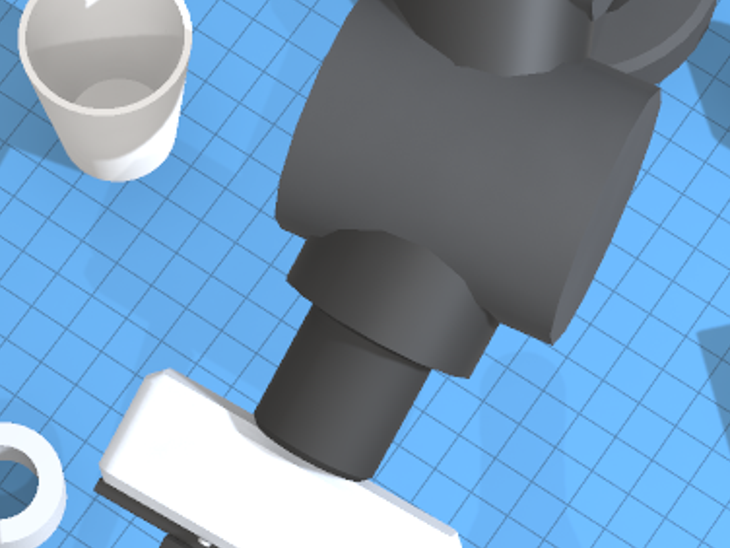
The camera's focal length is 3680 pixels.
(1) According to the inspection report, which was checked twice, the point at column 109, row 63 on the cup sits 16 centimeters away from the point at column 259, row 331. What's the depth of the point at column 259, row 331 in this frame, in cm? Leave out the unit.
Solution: 185
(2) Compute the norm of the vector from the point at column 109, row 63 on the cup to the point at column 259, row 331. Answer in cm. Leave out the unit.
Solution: 16
